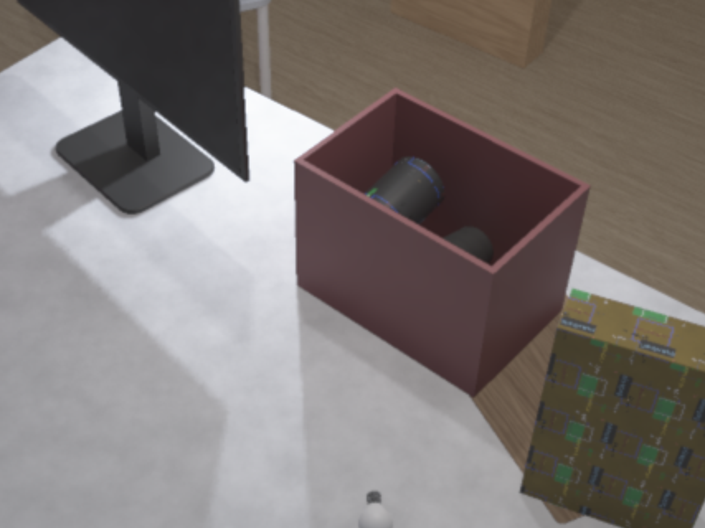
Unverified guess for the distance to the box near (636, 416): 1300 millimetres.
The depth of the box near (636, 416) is 1144 millimetres.
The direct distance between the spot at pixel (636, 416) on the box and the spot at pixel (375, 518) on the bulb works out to 304 millimetres.
